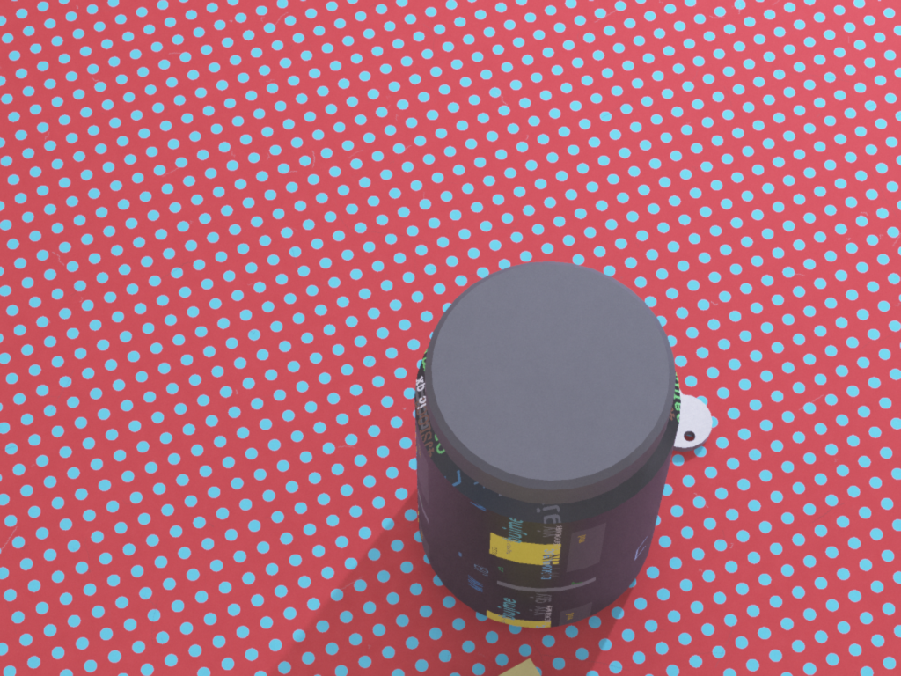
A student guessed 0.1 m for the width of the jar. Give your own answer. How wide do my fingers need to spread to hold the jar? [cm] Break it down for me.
Depth ≈ 66.0 cm
Edge pixels: (416, 444), (673, 444)
Apparent size = 673 - 416 = 257 px
Focal length ≈ 2290 px
True size = depth · apparent size / focal length = 66.0 · 257 / 2290 = 7.4 cm
